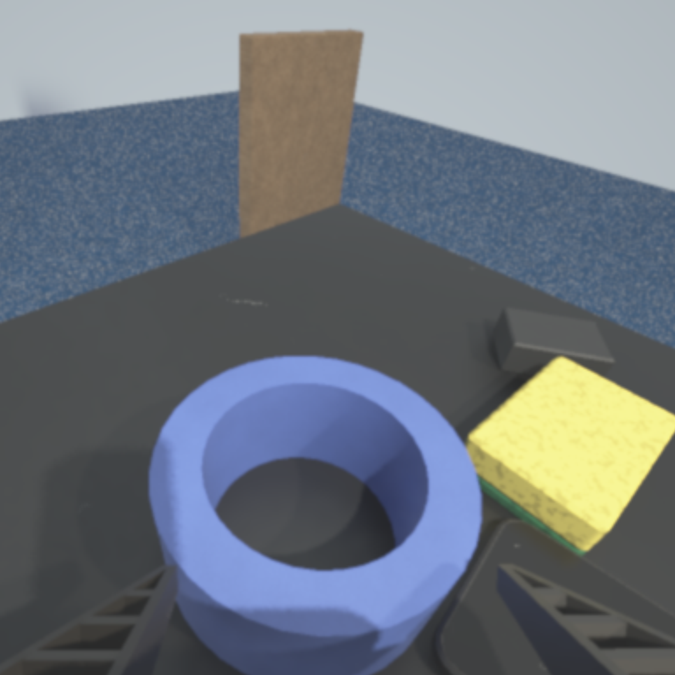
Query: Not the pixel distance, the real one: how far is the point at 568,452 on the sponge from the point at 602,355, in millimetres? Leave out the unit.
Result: 91
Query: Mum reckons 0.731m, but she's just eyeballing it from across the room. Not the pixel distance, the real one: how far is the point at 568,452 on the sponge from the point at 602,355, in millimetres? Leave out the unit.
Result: 91
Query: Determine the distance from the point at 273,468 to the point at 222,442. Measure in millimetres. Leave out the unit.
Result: 42
